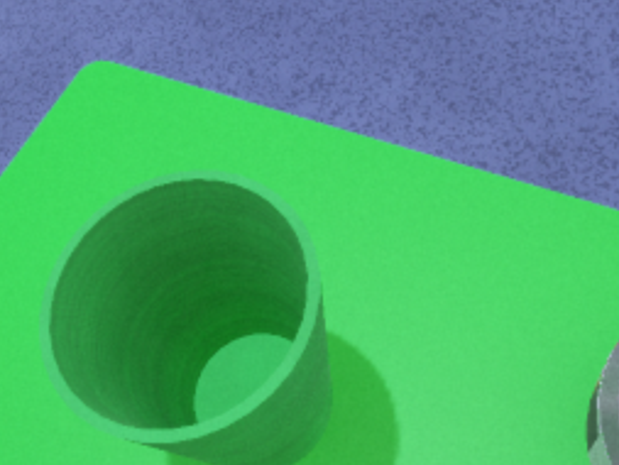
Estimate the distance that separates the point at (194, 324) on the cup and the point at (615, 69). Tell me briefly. Around 195 mm, point to point.
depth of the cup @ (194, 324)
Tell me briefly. About 248 mm.
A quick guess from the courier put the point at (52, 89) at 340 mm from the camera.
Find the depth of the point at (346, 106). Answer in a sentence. It's about 320 mm away.
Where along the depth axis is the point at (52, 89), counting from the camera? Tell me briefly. 362 mm, roughly.
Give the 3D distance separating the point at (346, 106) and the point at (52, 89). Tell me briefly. Approximately 156 mm.
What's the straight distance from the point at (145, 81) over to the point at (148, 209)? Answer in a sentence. It comes to 162 mm.
